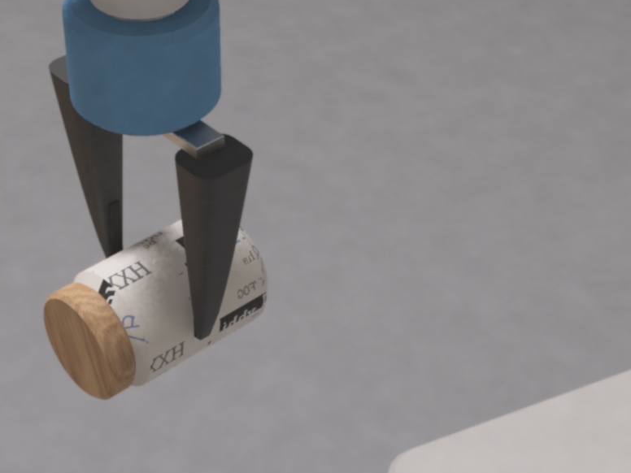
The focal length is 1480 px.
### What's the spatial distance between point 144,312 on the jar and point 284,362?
150 cm

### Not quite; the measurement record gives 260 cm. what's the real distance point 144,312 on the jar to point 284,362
260 cm

